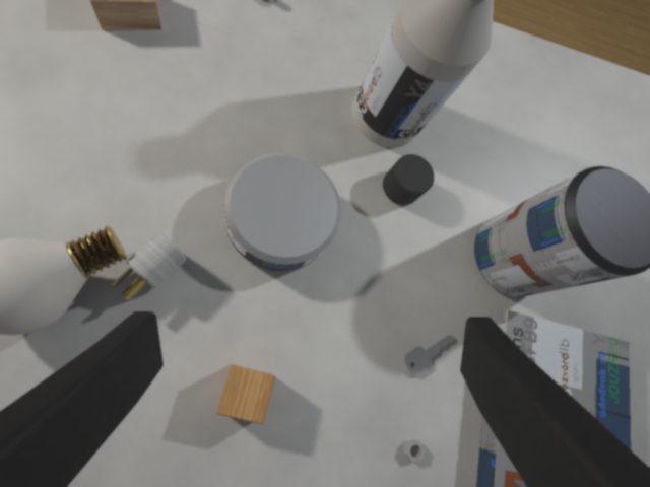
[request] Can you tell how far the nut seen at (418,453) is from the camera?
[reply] 29.8 cm
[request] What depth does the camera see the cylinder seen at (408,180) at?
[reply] 32.5 cm
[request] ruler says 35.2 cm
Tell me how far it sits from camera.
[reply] 35.2 cm
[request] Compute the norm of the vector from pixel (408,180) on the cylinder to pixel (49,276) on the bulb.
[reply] 27.4 cm
